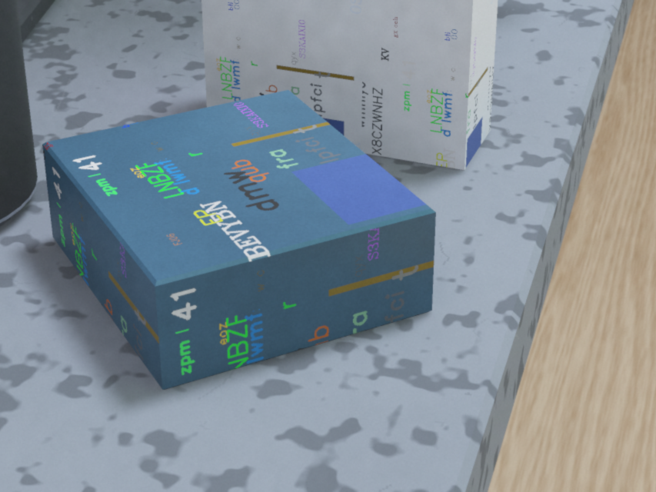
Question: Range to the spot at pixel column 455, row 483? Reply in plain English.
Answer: Along the camera's viewing axis, the spot at pixel column 455, row 483 is 11.9 inches out.

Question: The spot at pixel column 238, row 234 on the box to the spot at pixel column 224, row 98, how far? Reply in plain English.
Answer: From the spot at pixel column 238, row 234 on the box to the spot at pixel column 224, row 98 it is 4.5 inches.

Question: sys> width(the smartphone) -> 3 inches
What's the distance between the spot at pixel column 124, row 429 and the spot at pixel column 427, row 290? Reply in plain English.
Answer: As the crow flies, the spot at pixel column 124, row 429 to the spot at pixel column 427, row 290 is 3.2 inches.

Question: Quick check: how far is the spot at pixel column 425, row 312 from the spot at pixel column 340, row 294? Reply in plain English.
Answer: Measured point to point, the spot at pixel column 425, row 312 and the spot at pixel column 340, row 294 are 1.1 inches apart.

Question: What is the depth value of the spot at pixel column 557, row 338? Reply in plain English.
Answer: Along the camera's viewing axis, the spot at pixel column 557, row 338 is 66.3 inches out.

